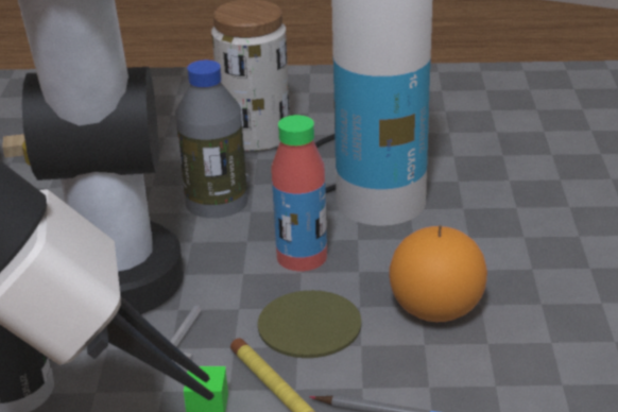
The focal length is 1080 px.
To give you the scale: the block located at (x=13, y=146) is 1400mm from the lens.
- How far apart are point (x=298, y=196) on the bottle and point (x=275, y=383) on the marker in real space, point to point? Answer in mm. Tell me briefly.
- 215mm
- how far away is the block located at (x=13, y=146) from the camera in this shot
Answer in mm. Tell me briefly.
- That's 1400mm.
